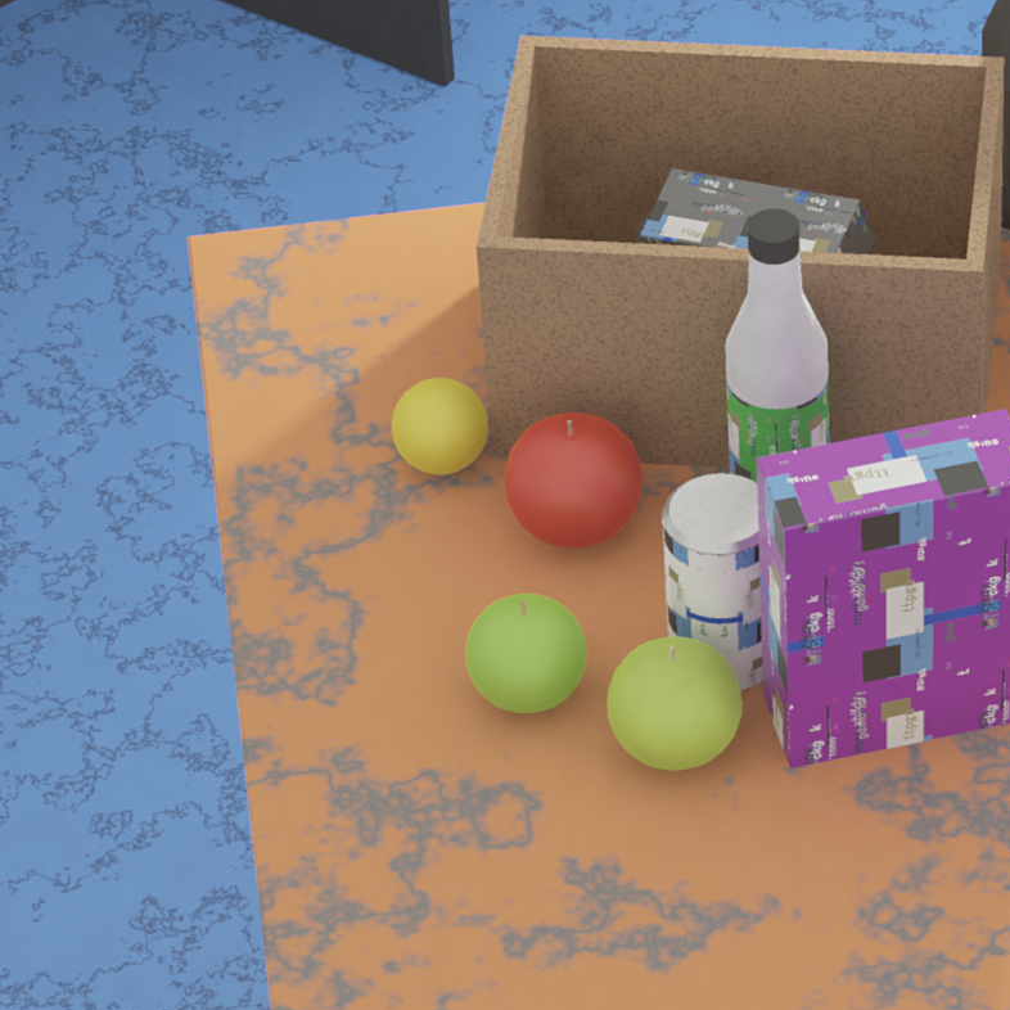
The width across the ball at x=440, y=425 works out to 0.06 m.
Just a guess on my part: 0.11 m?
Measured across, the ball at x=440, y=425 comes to 0.06 m.
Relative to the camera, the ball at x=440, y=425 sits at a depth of 3.04 m.
